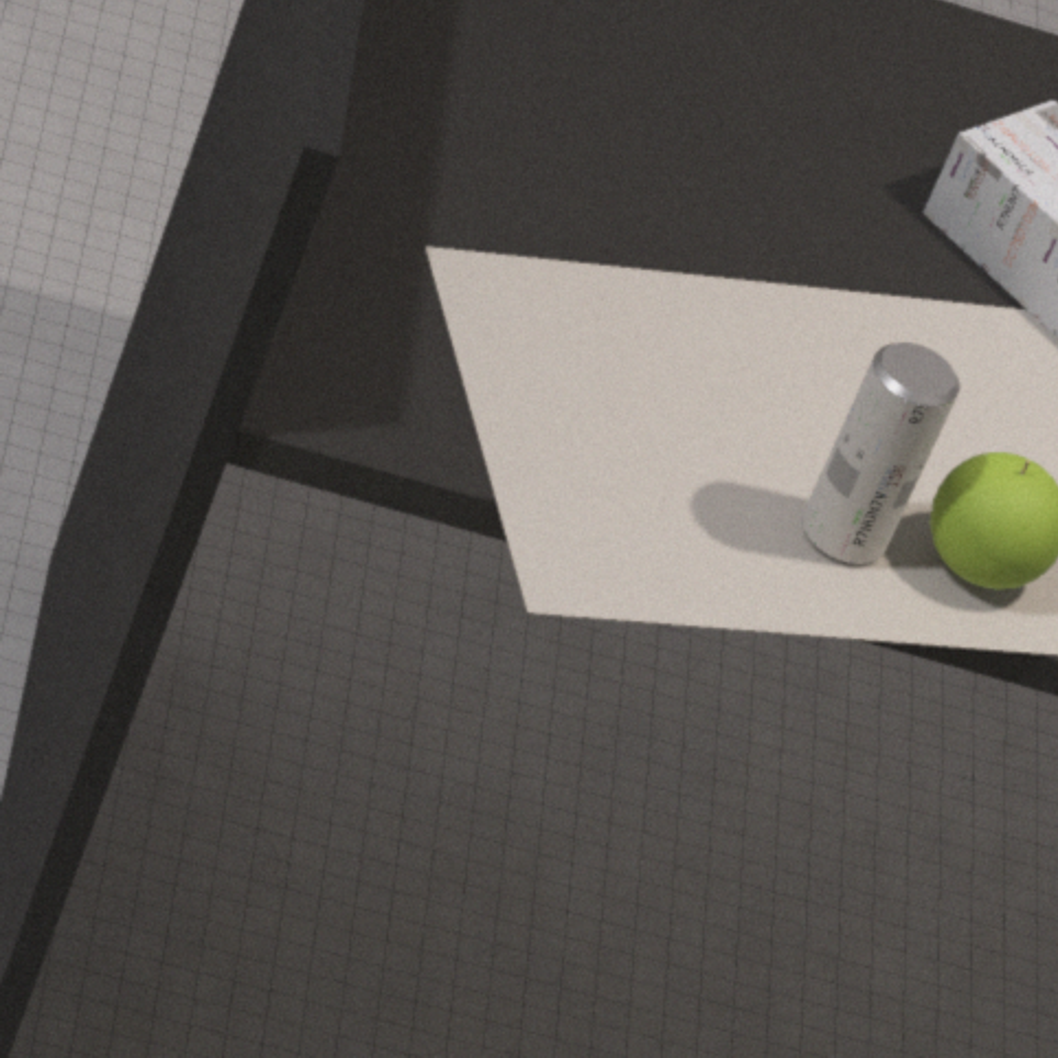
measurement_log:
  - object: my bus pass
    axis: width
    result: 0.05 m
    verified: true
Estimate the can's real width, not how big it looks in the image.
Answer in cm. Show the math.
Depth ≈ 332.8 cm
Edges: (840, 434), (921, 472)
Apparent size = √((921 - 840)² + (472 - 434)²) = 89 px
Focal length ≈ 5790 px
Actual size = depth · apparent size / focal length = 332.8 · 89 / 5790 = 5.1 cm
